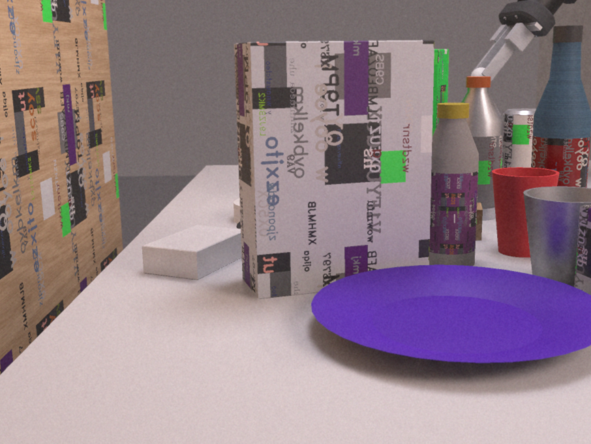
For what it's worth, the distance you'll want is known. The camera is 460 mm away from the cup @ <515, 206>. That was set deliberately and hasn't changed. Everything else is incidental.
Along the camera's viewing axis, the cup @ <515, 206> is 460 mm out.
